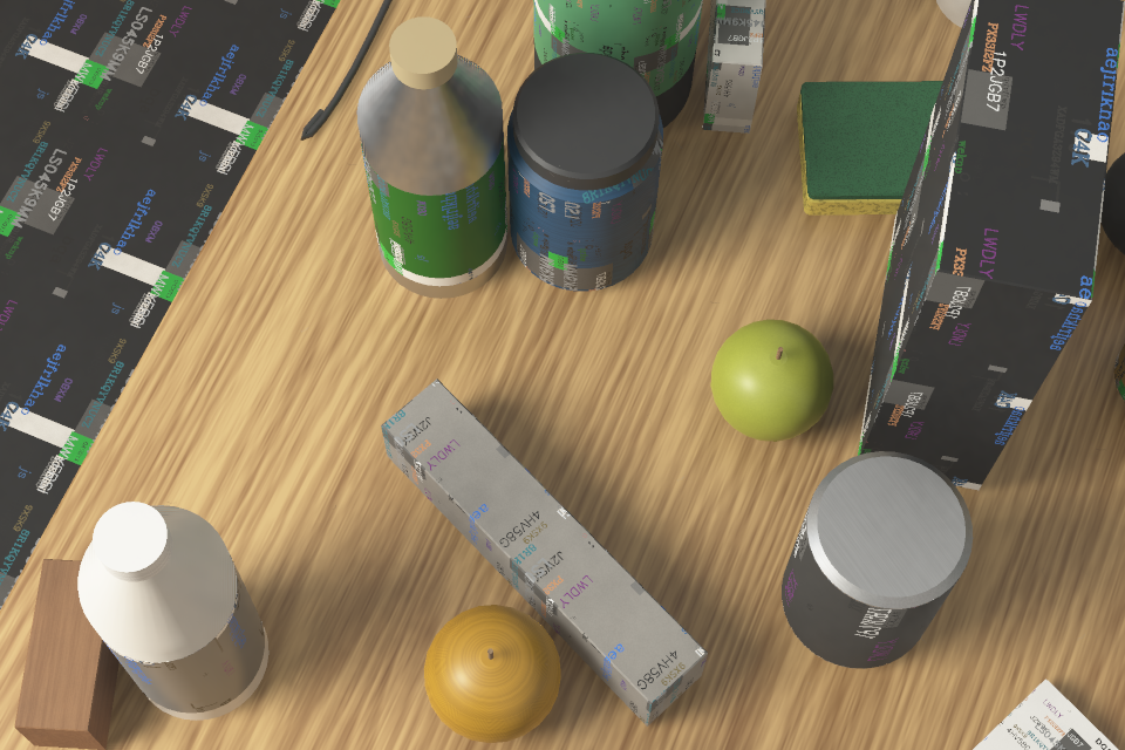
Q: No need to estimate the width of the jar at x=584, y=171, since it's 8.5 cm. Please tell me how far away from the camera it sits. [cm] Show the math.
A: True size ≈ 8.5 cm (from the question)
Edge pixels: (509, 172), (659, 172)
Size in pixels = 659 − 509 = 150 px
Focal length ≈ 1950 px
Distance from the camera = focal length × true size ÷ size in pixels = 1950 × 8.5 ÷ 150 = 110.5 cm
